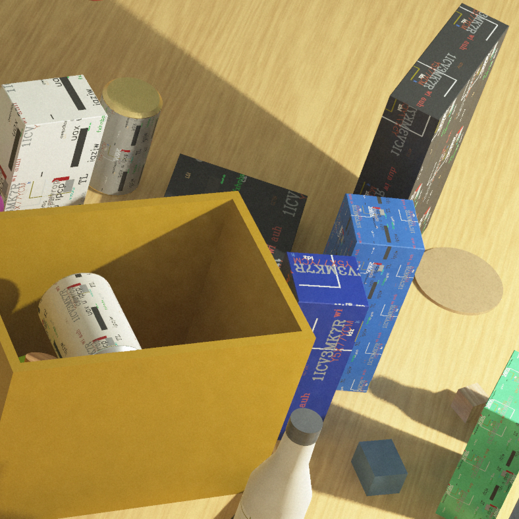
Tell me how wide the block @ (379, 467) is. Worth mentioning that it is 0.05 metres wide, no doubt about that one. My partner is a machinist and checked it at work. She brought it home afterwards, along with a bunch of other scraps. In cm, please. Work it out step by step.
Real size ≈ 5.0 cm (your figure)
So the width is 5.0 cm.
